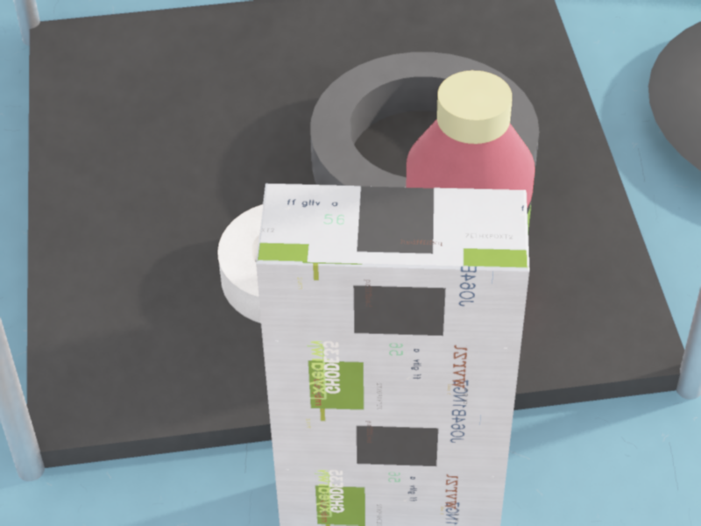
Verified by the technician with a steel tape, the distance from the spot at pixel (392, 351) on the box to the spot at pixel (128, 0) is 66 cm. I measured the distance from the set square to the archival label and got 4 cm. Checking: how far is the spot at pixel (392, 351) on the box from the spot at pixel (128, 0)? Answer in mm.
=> 660 millimetres
